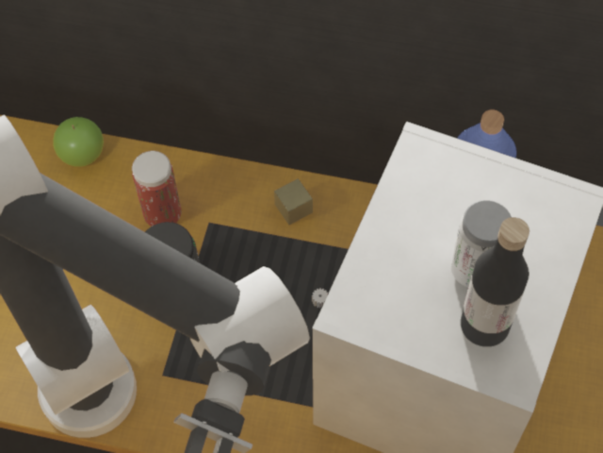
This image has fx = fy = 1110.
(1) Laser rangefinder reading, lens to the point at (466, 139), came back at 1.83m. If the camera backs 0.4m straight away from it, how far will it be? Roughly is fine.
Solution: That would be 2.23m.
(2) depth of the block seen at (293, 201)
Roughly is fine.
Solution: The camera is 2.07m from the block seen at (293, 201).
